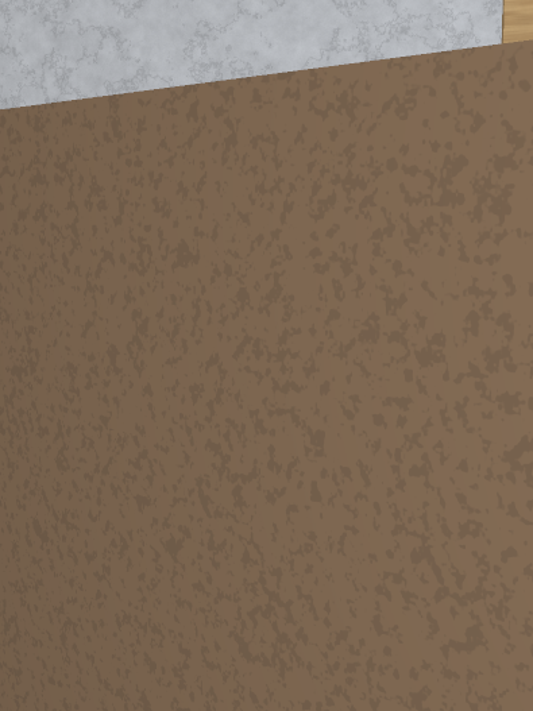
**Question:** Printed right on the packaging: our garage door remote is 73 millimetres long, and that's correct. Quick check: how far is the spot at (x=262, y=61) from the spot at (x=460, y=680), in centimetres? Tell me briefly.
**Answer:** roughly 347.8 centimetres

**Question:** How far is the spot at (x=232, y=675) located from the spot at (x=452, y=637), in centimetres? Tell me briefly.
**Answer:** Just about 5.2 centimetres.

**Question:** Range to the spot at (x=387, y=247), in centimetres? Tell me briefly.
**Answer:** 16.4 centimetres, roughly.

